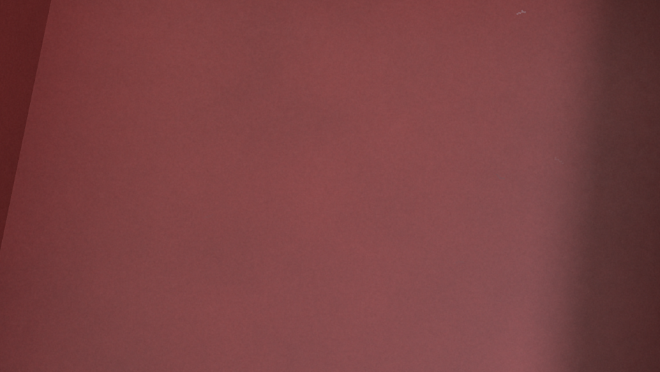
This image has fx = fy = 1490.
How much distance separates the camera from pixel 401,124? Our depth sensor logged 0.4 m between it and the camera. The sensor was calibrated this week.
The stated value is 0.4 m.
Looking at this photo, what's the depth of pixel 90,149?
That's 0.399 m.
